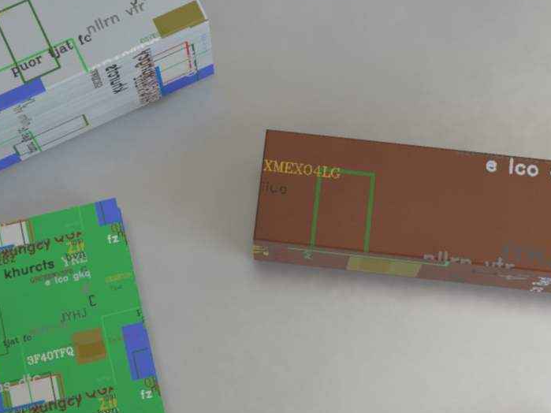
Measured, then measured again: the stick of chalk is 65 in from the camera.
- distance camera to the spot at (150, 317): 20.8 in
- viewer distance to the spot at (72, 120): 20.7 in
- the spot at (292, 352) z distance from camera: 20.7 in
